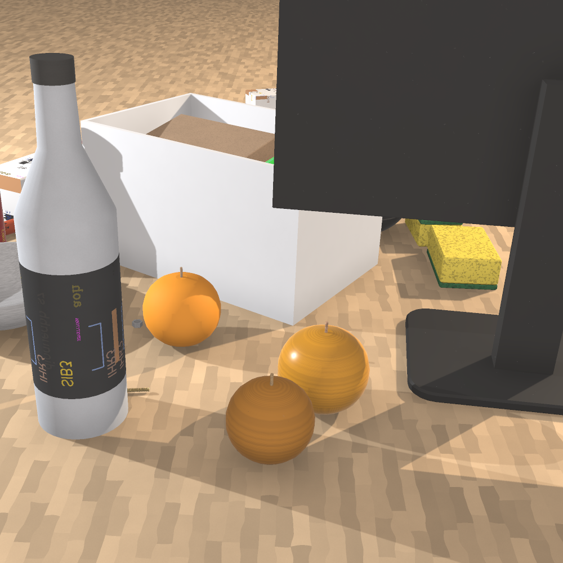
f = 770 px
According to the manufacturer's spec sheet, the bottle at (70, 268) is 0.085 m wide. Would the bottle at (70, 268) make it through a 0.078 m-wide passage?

No

